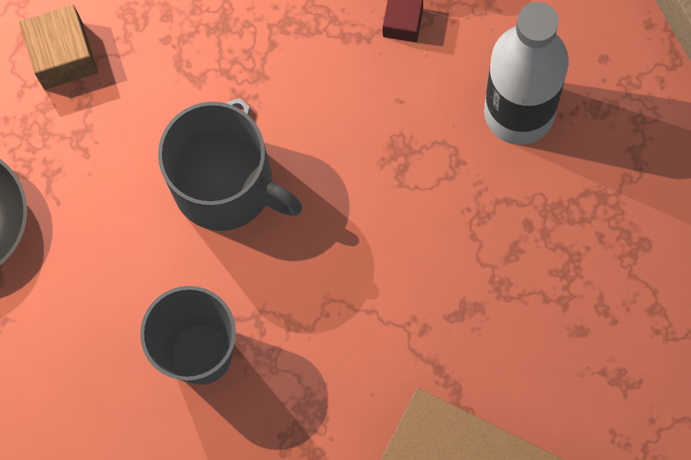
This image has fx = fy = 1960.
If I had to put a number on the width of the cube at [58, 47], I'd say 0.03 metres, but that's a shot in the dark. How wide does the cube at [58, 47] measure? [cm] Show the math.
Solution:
Depth ≈ 162.6 cm
Edges: (29, 56), (87, 38)
Span in the image = √((87 − 29)² + (56 − 38)²) = 61 px
Real span = depth × span in the image / focal length = 162.6 × 61 / 1960 = 5.1 cm
